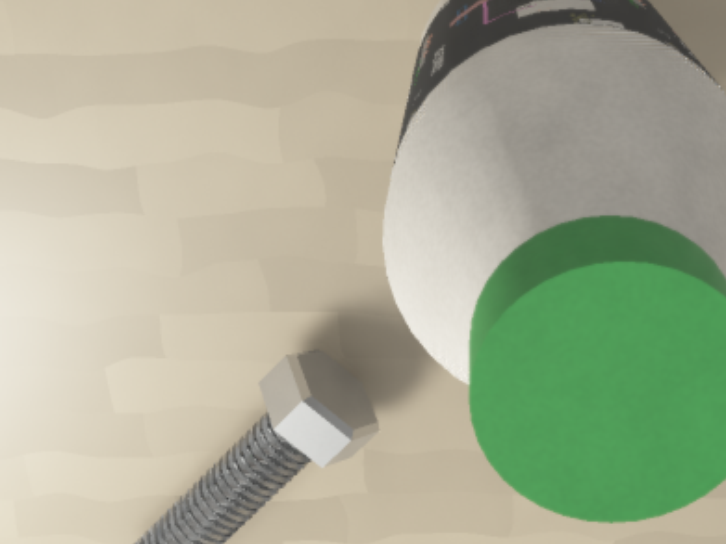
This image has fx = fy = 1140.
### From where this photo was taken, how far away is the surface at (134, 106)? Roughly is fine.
roughly 26 cm

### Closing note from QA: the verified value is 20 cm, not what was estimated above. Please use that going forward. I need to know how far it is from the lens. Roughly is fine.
20 cm

